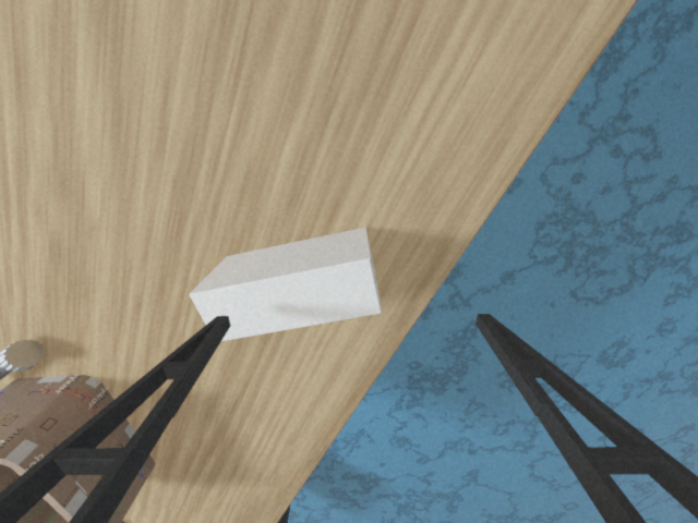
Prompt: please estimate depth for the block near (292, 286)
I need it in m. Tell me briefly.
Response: Along the camera's viewing axis, the block near (292, 286) is 0.118 m out.

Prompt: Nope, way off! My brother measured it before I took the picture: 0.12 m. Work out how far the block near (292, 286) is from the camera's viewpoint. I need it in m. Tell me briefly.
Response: The z-distance from the camera to the block near (292, 286) is 0.12 m.

